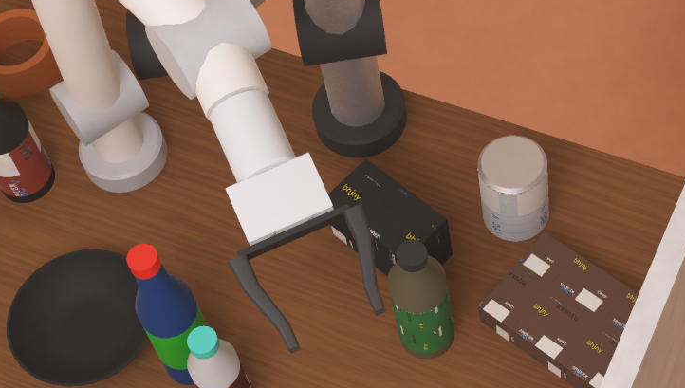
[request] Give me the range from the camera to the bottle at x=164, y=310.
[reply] 1.56 meters
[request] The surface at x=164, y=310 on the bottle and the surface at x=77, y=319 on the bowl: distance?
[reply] 0.22 meters
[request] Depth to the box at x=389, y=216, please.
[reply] 1.68 meters
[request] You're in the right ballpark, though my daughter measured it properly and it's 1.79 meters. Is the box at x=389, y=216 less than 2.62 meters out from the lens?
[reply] yes
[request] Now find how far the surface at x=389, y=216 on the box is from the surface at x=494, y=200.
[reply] 0.12 meters
